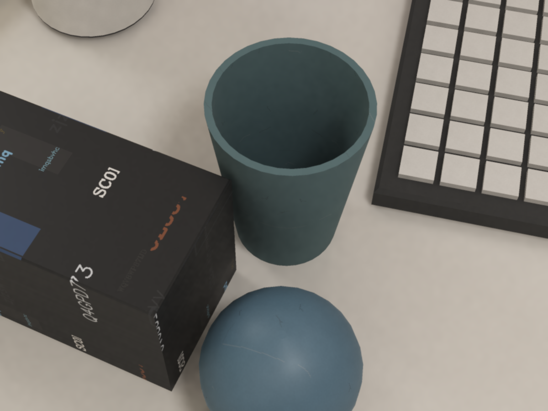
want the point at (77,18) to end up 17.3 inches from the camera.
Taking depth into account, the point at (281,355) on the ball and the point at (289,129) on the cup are 4.6 inches apart.
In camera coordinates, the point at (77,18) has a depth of 18.5 inches.
